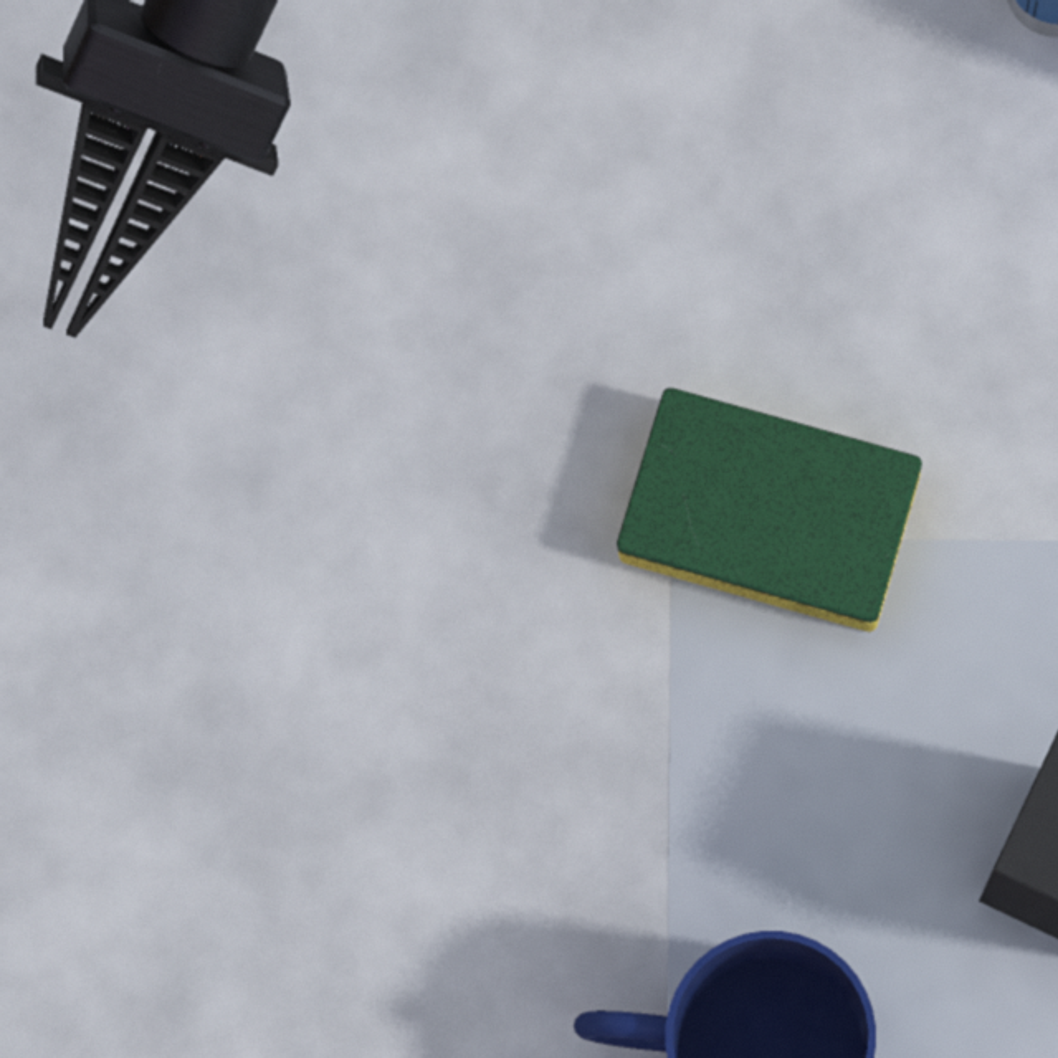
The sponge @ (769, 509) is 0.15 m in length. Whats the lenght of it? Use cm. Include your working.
True size ≈ 15.0 cm (as stated)
Answer: 15.0 cm
